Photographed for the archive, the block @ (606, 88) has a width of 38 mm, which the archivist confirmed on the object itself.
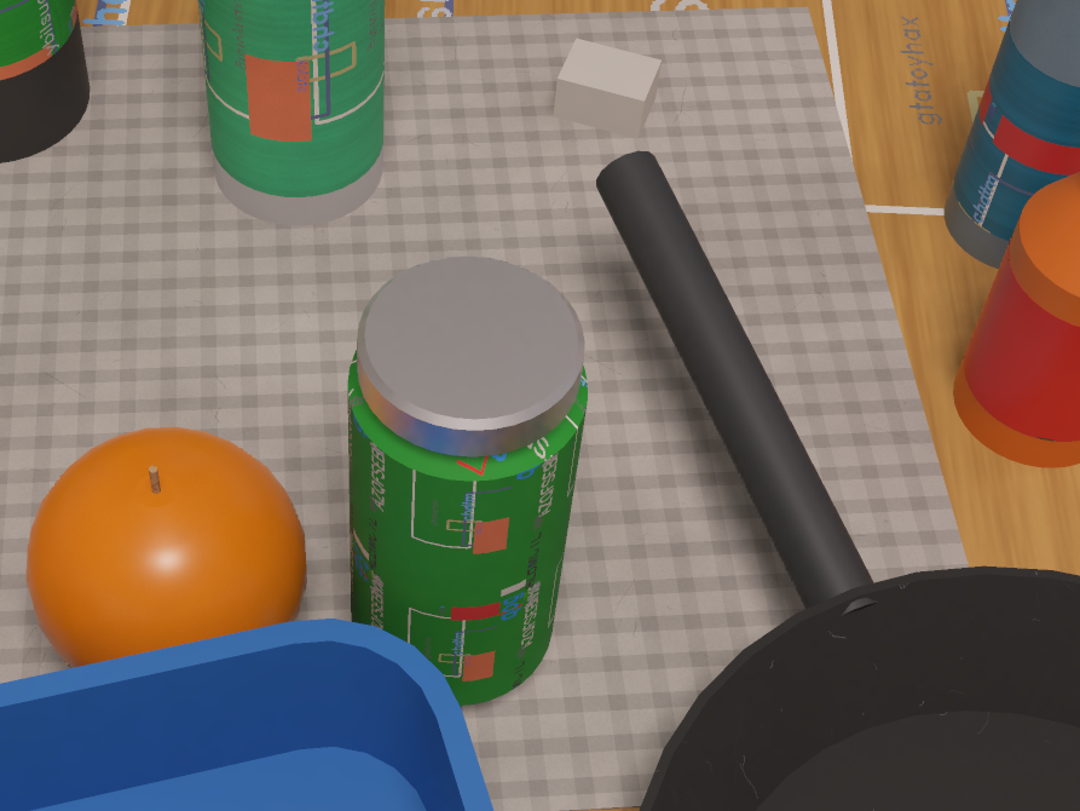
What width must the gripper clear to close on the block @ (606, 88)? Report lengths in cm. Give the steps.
Physical size = 3.8 cm (given)
There's nothing to calculate: the width is 3.8 cm.
